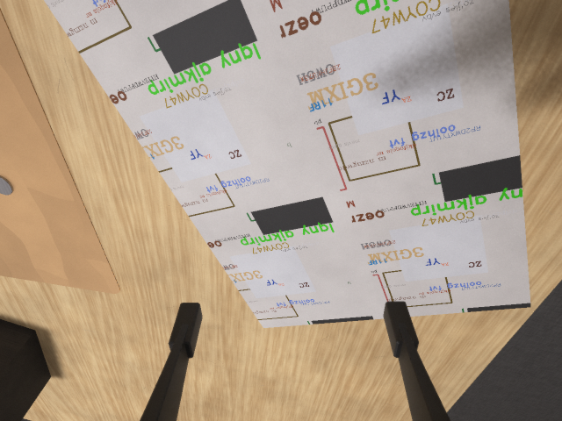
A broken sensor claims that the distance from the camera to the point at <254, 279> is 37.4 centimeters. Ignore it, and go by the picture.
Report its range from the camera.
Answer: 31.2 centimeters
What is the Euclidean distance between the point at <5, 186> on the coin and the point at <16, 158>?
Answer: 3.3 centimeters
